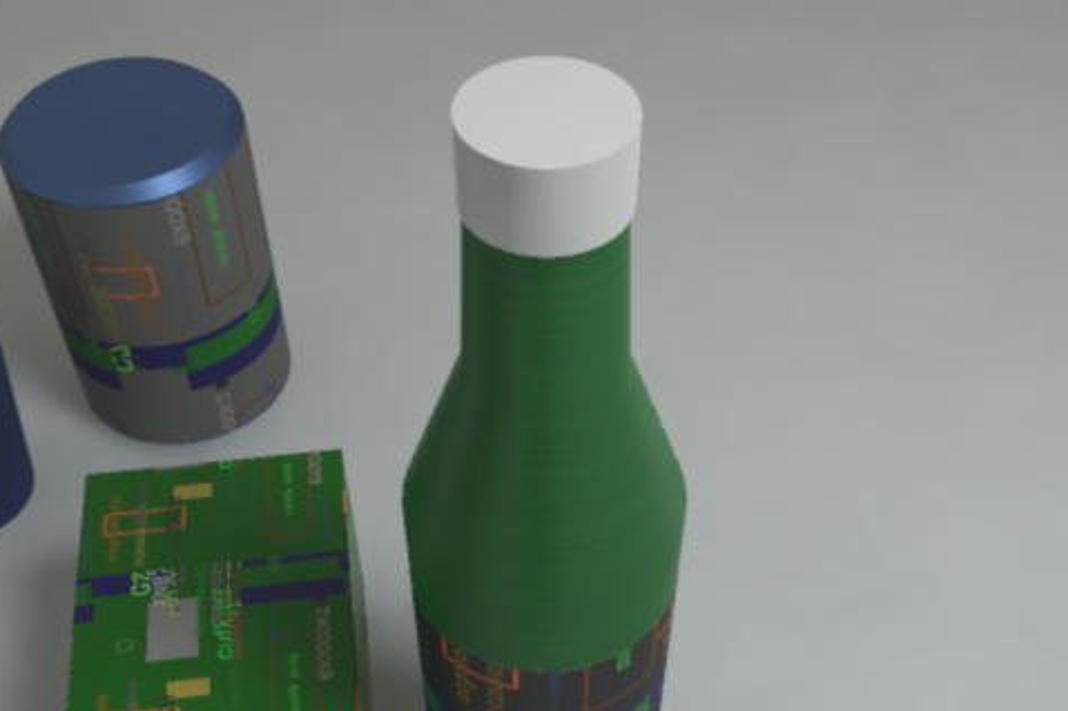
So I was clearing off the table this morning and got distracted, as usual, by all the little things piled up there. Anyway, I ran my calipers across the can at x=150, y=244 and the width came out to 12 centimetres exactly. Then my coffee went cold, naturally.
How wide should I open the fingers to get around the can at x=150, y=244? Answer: It's 12 centimetres, as stated.
